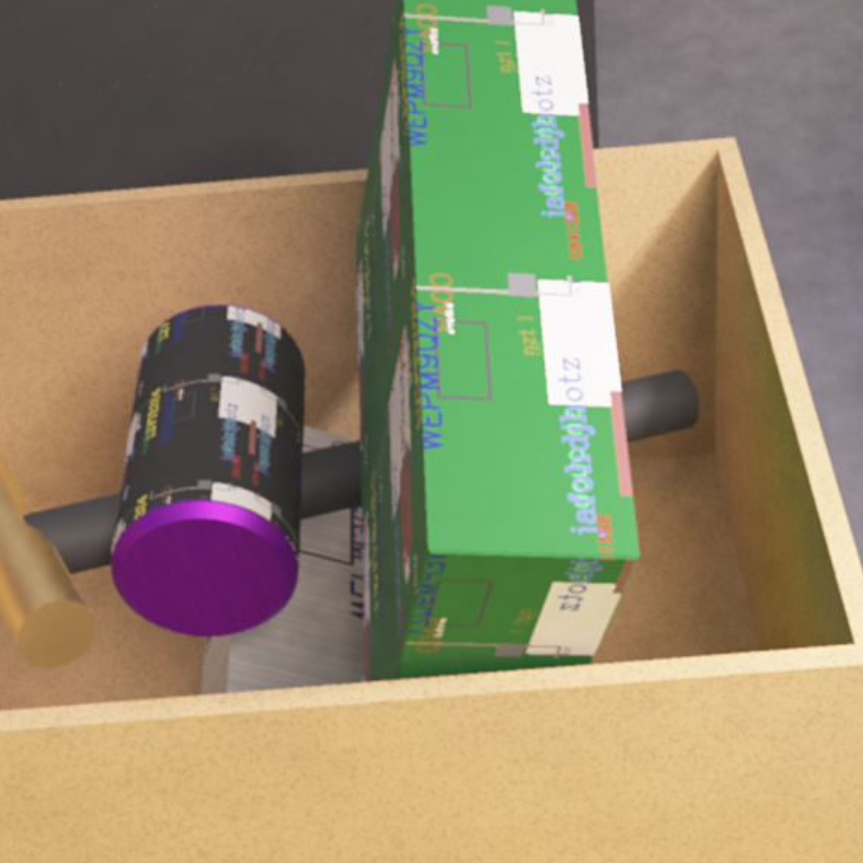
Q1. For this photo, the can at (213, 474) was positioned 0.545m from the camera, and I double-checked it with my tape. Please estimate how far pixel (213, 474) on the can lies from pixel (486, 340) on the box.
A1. 0.114m

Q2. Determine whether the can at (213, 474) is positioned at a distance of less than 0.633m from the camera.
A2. Yes

